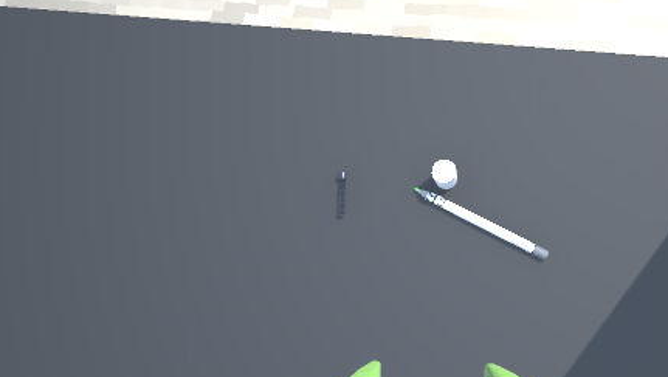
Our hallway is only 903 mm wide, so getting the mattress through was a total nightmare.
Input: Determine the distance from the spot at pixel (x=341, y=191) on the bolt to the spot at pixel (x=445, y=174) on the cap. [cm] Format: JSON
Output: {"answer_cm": 10}
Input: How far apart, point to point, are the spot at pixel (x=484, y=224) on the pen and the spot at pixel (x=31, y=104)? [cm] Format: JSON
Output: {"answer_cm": 51.6}
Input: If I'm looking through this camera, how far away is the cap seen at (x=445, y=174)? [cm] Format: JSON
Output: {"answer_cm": 37.6}
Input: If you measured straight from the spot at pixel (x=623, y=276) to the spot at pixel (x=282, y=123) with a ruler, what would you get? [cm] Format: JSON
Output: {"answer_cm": 33.4}
